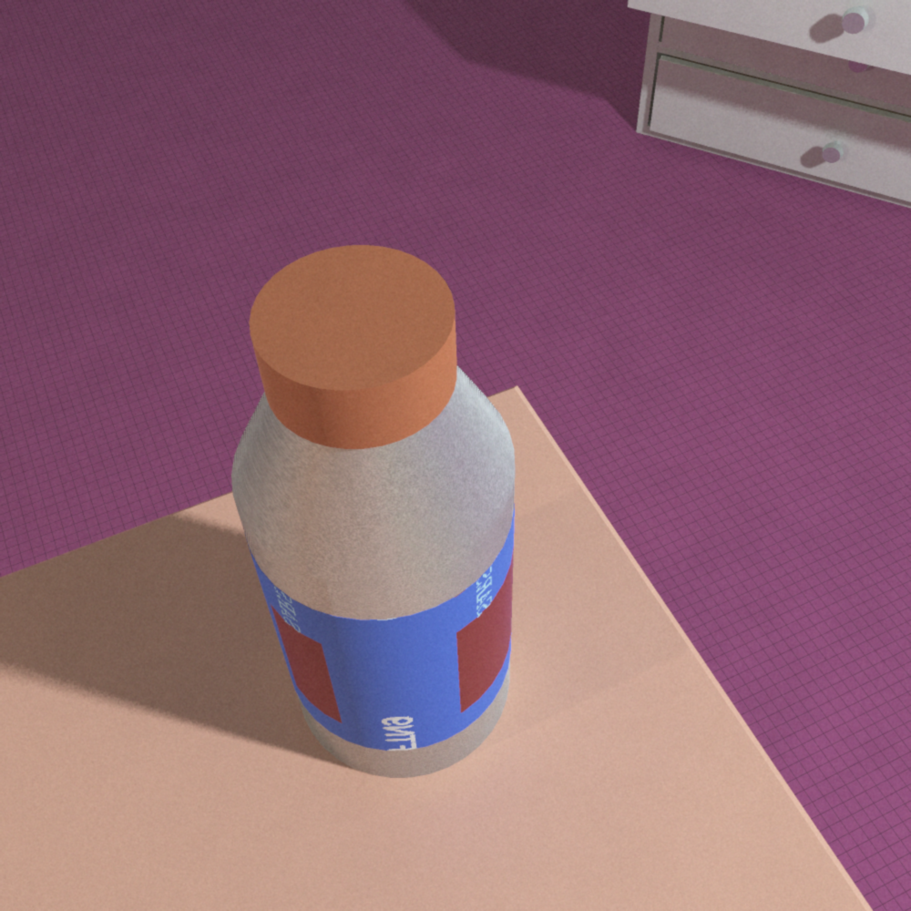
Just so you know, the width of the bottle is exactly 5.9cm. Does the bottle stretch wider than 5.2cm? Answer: Yes
